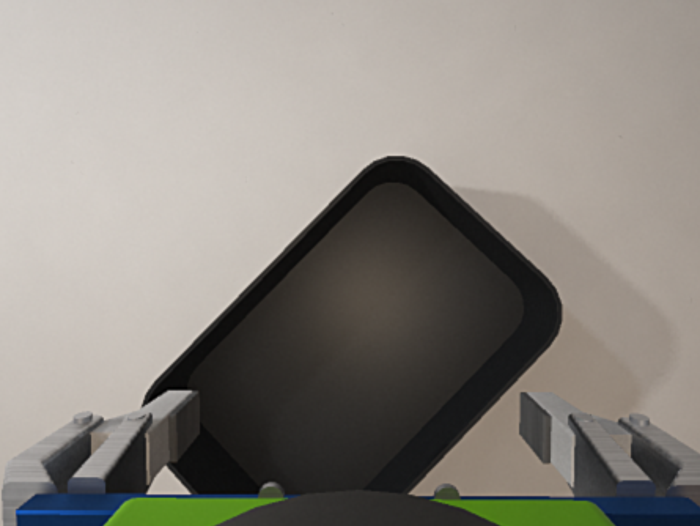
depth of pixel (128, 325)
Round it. 0.25 meters
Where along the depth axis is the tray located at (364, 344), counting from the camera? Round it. 0.24 meters
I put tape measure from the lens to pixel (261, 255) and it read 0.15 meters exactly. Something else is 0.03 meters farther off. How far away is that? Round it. 0.18 meters
